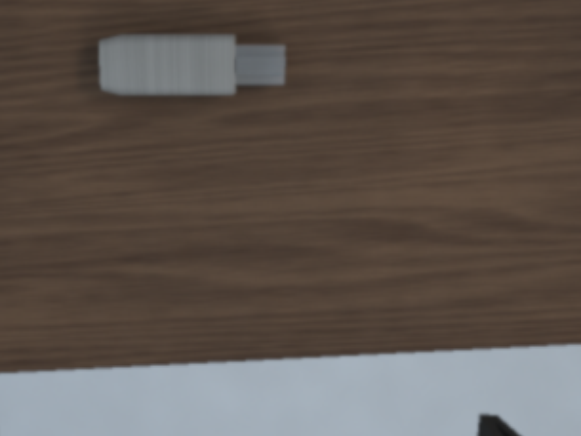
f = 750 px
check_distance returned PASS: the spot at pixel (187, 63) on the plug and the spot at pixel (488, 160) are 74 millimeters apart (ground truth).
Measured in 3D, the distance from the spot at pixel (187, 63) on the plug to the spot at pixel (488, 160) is 74 millimeters.
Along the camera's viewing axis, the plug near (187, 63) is 164 millimeters out.
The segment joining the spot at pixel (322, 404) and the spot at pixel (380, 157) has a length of 743 millimeters.
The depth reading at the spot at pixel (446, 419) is 899 millimeters.
